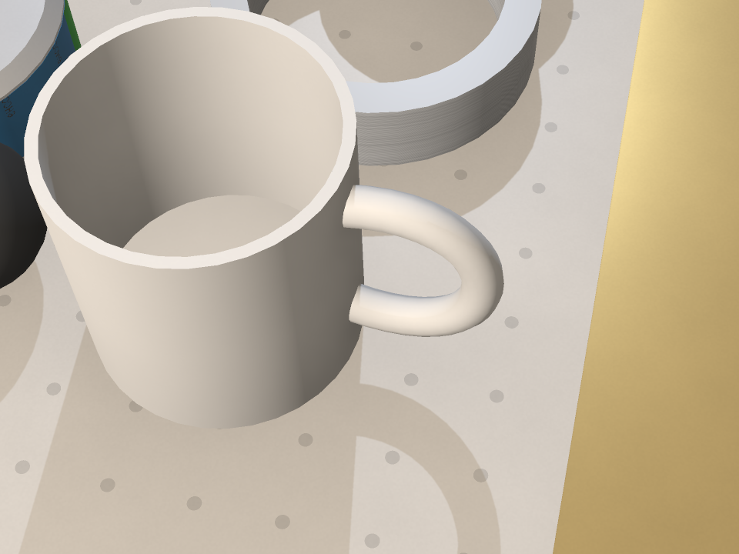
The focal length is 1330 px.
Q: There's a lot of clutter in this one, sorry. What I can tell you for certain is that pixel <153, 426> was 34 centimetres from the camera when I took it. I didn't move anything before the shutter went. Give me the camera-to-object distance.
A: 34 centimetres
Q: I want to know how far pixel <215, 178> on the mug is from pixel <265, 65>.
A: 5.3 centimetres
